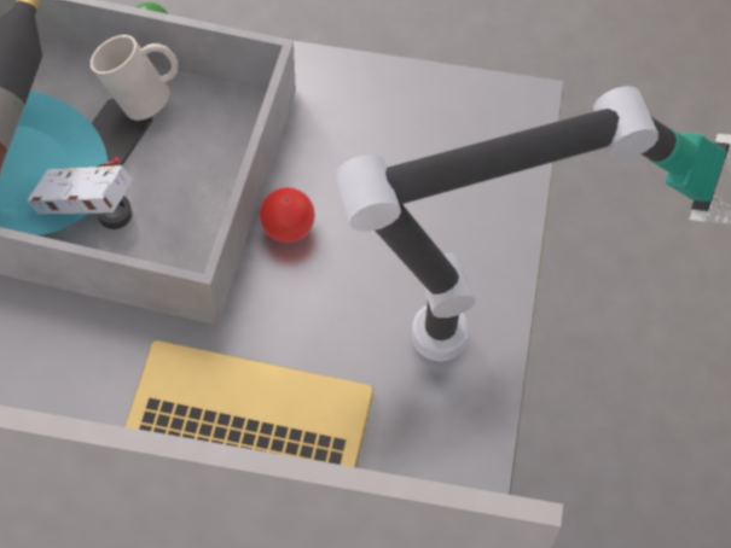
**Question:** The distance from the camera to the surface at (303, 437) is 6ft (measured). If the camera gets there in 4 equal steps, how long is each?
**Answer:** 1.5ft.

